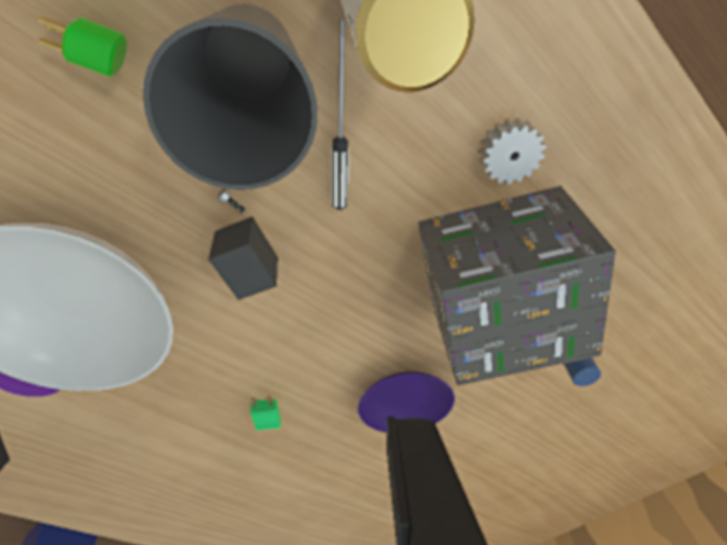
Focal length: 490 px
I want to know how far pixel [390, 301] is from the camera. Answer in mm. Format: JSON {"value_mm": 498}
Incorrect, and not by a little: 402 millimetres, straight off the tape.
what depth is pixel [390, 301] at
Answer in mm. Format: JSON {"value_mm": 402}
